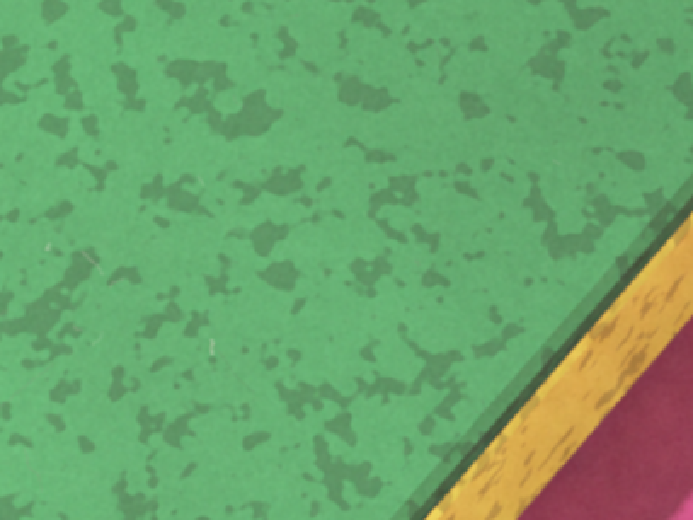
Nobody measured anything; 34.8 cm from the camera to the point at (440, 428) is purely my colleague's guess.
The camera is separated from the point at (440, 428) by 36.3 cm.
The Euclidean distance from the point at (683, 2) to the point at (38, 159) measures 5.6 cm.
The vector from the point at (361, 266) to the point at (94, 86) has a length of 2.8 cm.
